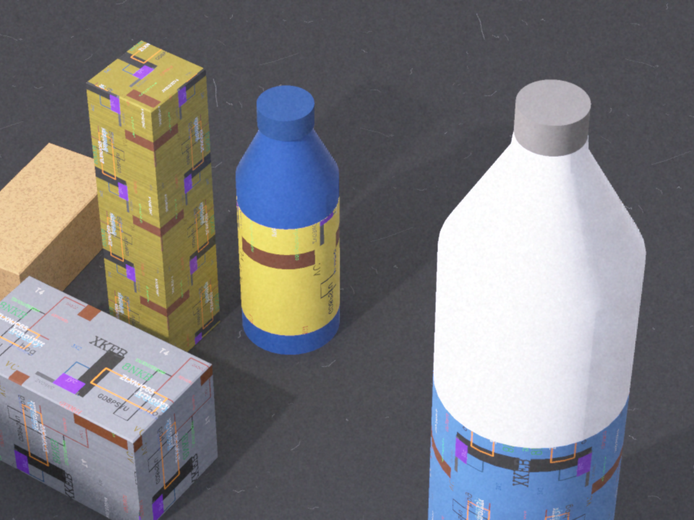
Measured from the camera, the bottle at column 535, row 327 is 89.3 cm away.
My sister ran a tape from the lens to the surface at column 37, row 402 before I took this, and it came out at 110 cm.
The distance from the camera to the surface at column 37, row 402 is 110 cm.
